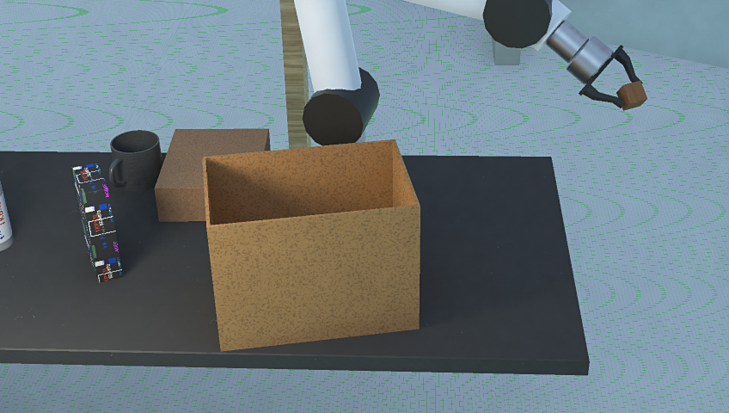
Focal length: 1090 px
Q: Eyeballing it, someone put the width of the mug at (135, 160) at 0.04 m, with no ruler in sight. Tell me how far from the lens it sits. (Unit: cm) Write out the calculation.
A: Actual size ~ 9.1 cm
Edge pixels: (113, 160), (162, 160)
Size in pixels = 162 - 113 = 49 px
Distance = focal length * actual size / size in pixels = 1090 * 9.1 / 49 = 202.4 cm
